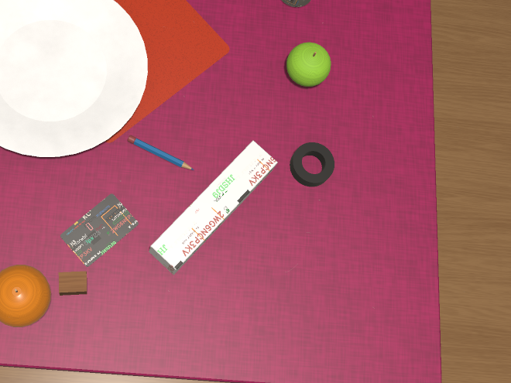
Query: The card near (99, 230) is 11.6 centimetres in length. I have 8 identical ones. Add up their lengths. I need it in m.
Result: 0.928 metres
